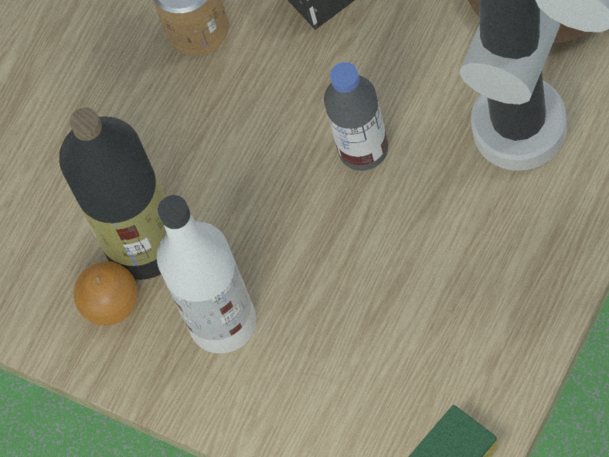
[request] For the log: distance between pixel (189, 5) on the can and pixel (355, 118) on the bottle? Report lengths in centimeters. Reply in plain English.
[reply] As the crow flies, pixel (189, 5) on the can to pixel (355, 118) on the bottle is 25 centimeters.
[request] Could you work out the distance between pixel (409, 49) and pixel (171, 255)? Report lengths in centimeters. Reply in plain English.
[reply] Between pixel (409, 49) and pixel (171, 255), the distance is 47 centimeters.
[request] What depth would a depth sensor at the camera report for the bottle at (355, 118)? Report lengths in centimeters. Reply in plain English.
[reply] The camera depth at the bottle at (355, 118) is 264 centimeters.
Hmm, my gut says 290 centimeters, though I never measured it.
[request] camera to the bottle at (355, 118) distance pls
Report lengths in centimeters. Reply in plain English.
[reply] The camera depth at the bottle at (355, 118) is 264 centimeters.
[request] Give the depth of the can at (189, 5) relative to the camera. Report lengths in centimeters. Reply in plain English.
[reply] Seen from the camera, the can at (189, 5) lies at a depth of 275 centimeters.
